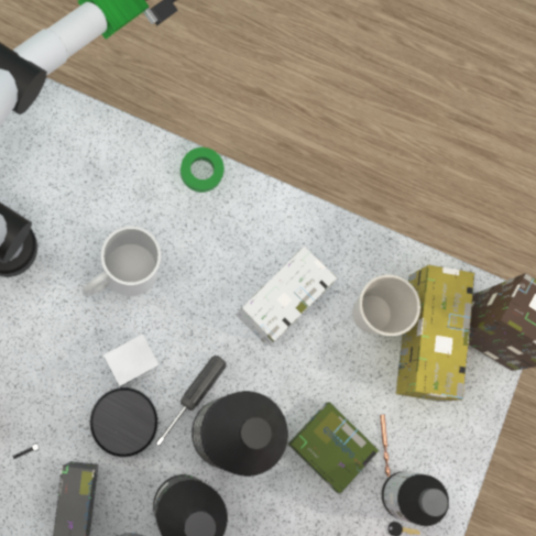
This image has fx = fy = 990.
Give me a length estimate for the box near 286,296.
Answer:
The longest visible dimension of the box near 286,296 is 12 cm.
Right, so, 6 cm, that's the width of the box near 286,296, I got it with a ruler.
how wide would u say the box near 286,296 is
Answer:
In reality, the box near 286,296 is 6 cm wide.
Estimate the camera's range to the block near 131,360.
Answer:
Seen from the camera, the block near 131,360 lies at a depth of 131 cm.
